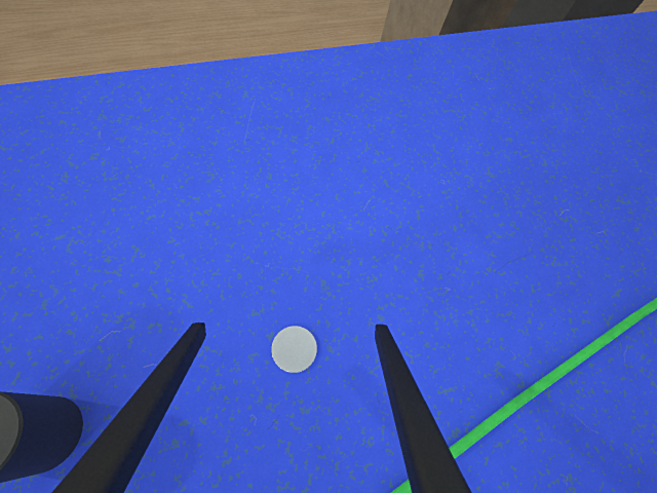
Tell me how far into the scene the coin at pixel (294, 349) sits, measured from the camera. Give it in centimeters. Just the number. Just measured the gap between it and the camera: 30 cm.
30
